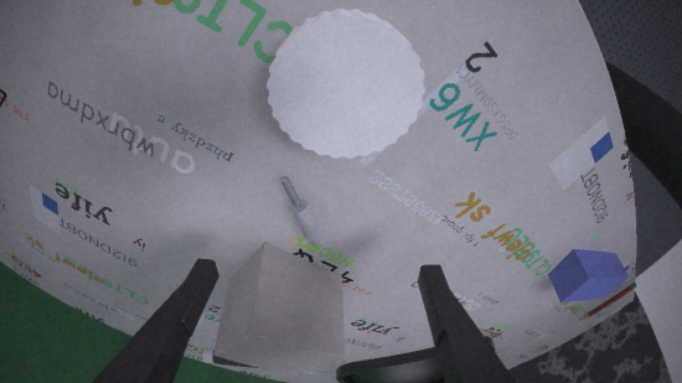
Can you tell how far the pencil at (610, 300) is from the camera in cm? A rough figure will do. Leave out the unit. 29
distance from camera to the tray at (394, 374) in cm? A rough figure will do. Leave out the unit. 38
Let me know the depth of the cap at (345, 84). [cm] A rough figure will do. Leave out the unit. 9
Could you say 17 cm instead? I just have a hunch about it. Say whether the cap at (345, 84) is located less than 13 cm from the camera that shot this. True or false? true
